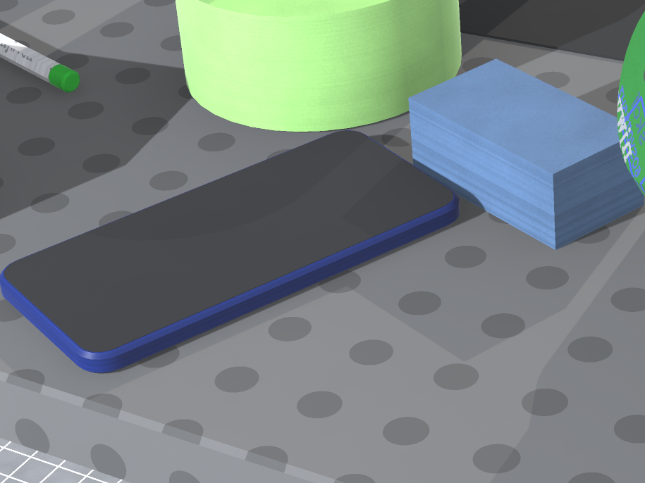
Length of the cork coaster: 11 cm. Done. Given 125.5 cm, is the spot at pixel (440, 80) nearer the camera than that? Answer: Yes.
